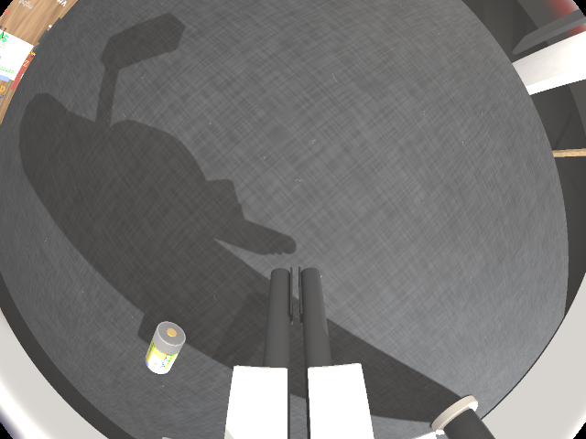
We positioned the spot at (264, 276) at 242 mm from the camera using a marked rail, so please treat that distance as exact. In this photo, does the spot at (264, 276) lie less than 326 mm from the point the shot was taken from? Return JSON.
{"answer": true}
